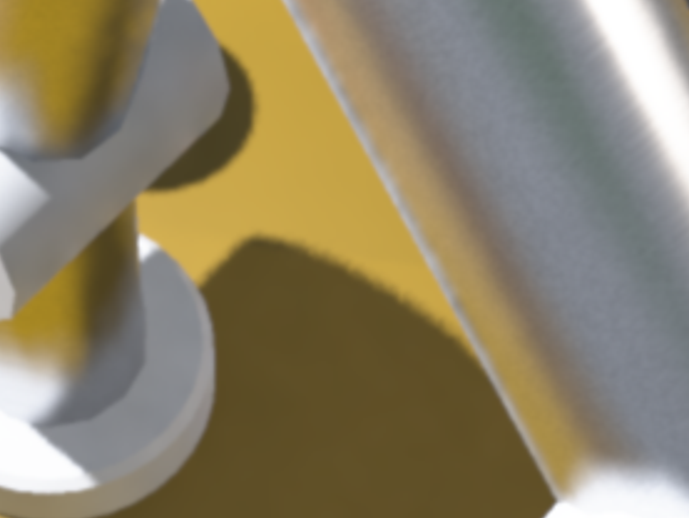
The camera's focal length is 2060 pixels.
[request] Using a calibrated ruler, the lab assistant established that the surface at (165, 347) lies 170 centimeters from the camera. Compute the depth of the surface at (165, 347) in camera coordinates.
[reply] 170 centimeters
